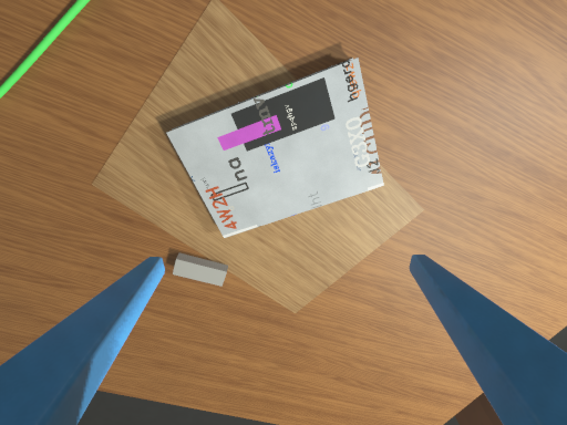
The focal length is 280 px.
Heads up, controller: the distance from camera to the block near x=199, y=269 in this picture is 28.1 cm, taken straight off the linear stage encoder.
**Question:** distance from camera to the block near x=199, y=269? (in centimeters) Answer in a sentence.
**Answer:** I'll go with the given 28.1 cm.

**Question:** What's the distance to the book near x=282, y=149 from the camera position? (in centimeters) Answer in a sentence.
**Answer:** It's 22.4 cm away.

